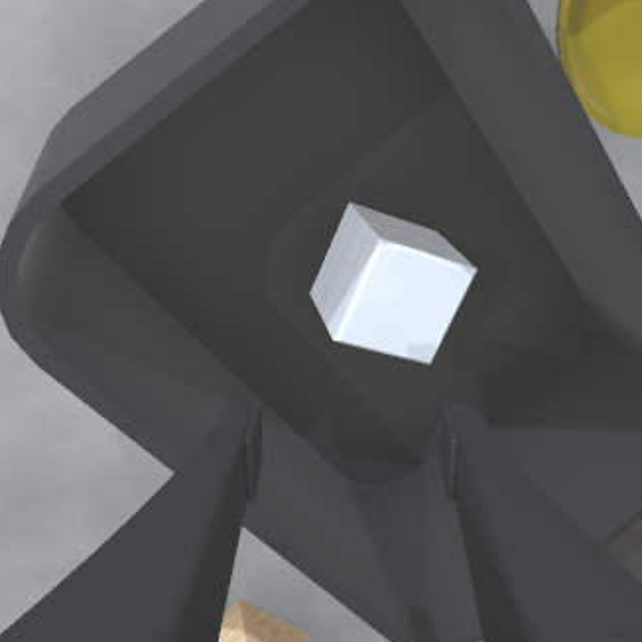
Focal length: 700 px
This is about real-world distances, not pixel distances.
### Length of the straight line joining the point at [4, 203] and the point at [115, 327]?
64 millimeters.

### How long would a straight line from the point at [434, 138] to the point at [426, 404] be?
121 millimeters.

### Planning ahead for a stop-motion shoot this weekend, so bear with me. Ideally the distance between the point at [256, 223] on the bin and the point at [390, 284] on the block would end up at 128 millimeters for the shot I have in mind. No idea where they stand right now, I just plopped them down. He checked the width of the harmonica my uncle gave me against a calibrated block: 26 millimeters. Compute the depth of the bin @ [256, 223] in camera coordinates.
254 millimeters.

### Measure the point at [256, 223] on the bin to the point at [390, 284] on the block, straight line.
56 millimeters.

